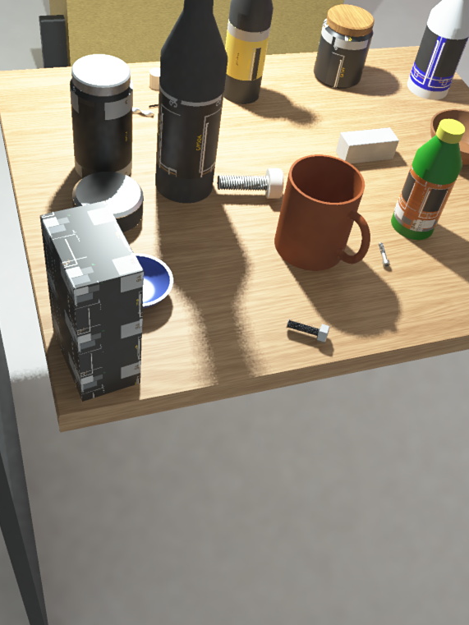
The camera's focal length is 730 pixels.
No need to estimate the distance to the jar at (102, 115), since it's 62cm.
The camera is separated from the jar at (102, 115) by 62cm.
